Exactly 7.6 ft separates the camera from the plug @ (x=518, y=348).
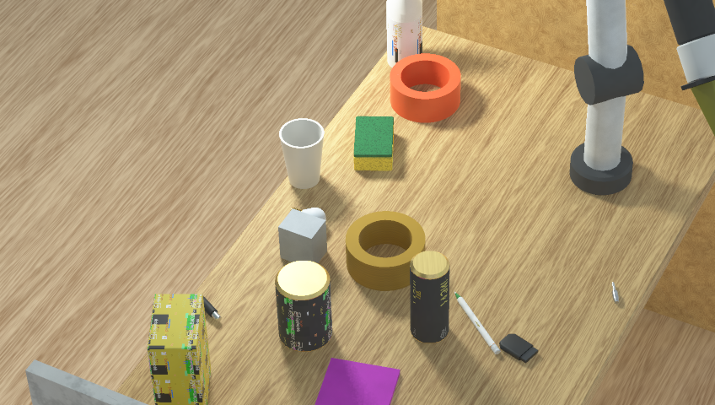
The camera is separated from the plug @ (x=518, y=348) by 7.6 ft.
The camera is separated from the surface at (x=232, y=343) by 7.7 ft.
